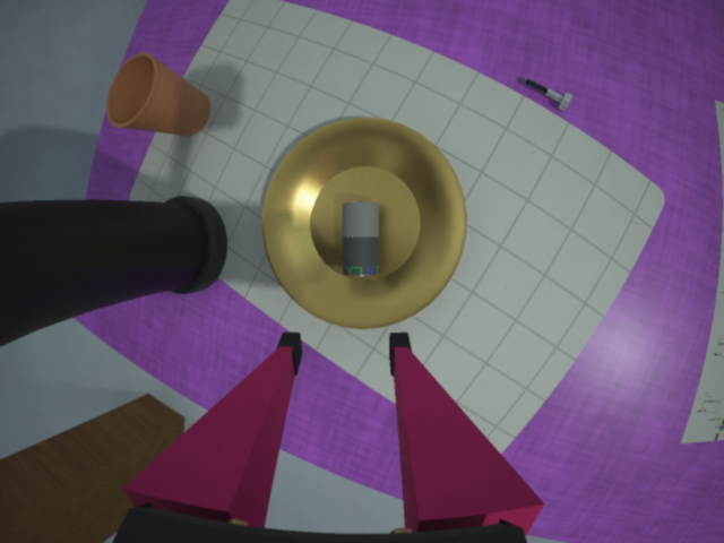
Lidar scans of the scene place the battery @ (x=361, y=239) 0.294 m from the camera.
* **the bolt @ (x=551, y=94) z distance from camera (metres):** 0.263
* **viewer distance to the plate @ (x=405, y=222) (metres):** 0.313
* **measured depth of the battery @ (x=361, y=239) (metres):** 0.294
